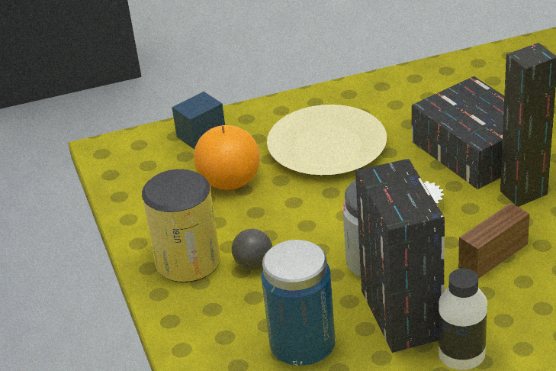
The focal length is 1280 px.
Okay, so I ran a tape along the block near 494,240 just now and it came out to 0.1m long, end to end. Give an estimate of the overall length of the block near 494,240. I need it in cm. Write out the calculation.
Actual size ≈ 10.0 cm (as stated)
So the length is 10.0 cm.
